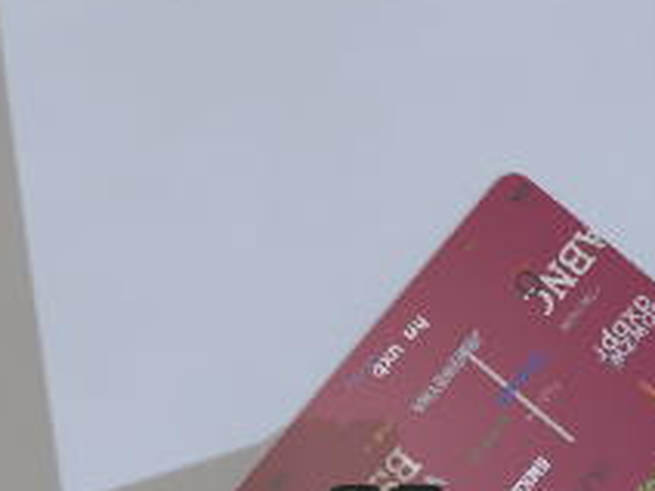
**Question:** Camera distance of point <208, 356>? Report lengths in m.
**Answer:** 0.174 m.

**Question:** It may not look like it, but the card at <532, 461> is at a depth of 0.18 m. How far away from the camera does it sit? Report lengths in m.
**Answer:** 0.18 m.

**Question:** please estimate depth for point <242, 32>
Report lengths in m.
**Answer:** 0.191 m.

